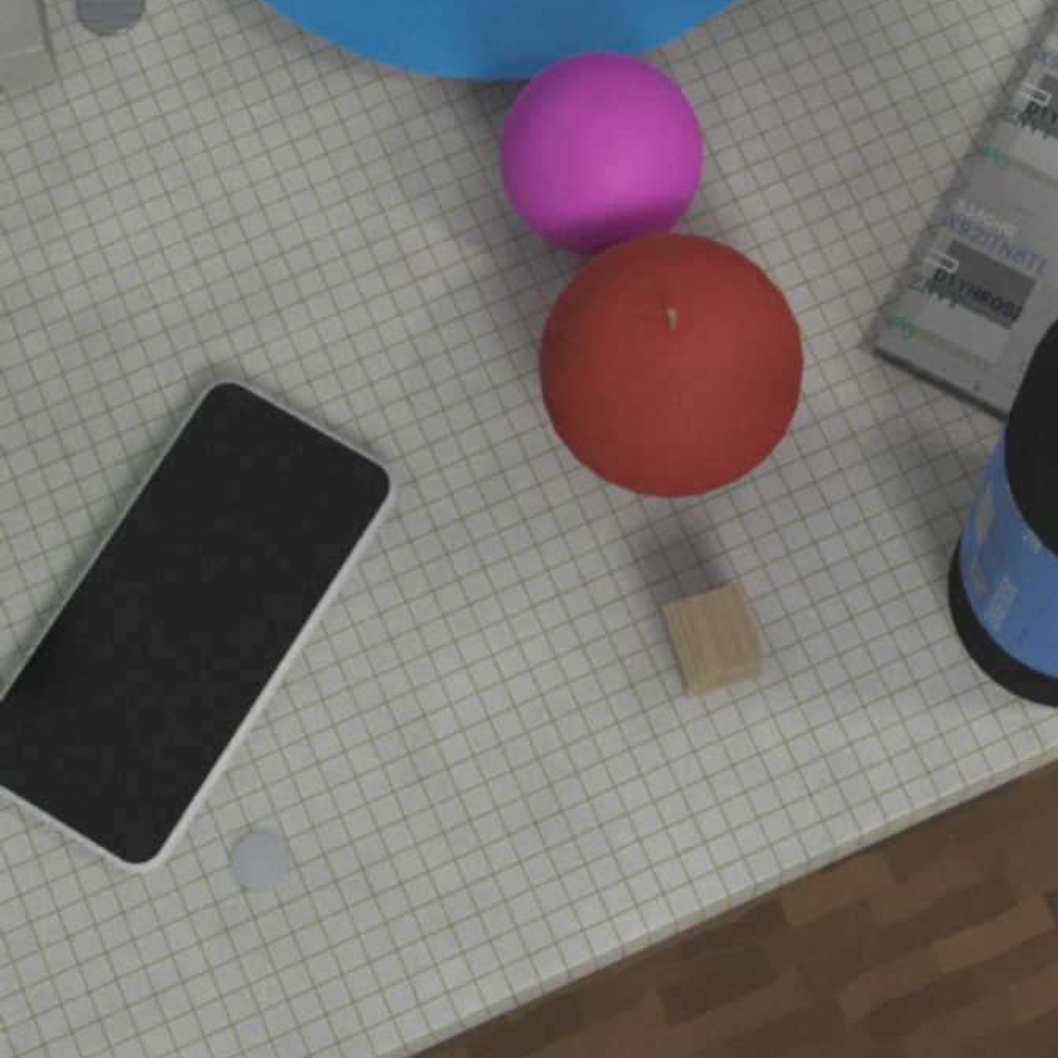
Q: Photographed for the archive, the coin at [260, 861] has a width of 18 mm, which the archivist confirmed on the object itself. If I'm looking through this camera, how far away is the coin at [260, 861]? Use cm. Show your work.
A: Real size = 1.8 cm (as stated)
Edges: (232, 862), (289, 862)
Size in pixels = 289 - 232 = 57 px
Focal length ≈ 2760 px
Depth = focal length * real size / size in pixels = 2760 * 1.8 / 57 = 87.2 cm
